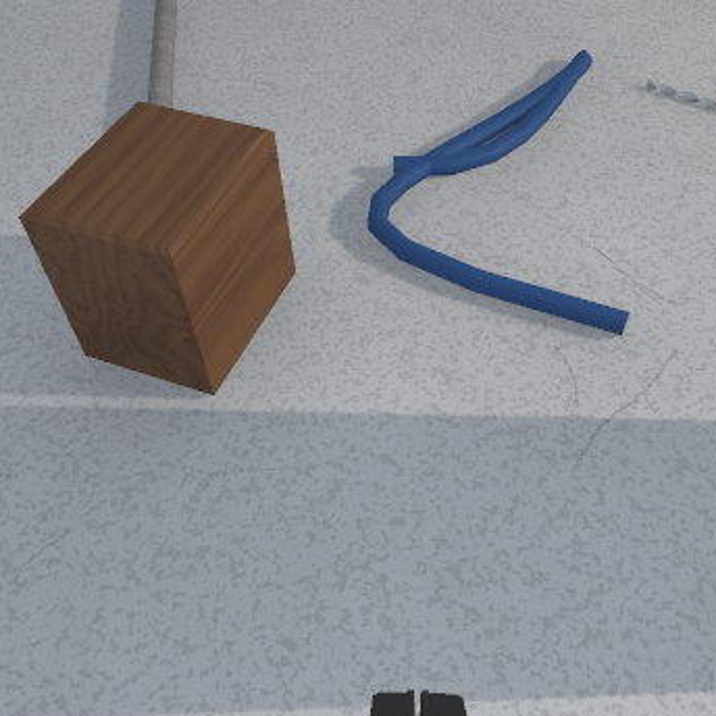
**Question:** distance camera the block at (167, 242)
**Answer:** Around 169 mm.

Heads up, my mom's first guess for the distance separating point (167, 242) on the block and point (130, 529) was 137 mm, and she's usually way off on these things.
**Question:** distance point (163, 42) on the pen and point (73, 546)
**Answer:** roughly 198 mm

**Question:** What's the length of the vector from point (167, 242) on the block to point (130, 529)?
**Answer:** Looks like 63 mm.

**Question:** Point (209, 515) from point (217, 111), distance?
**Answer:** Approximately 159 mm.

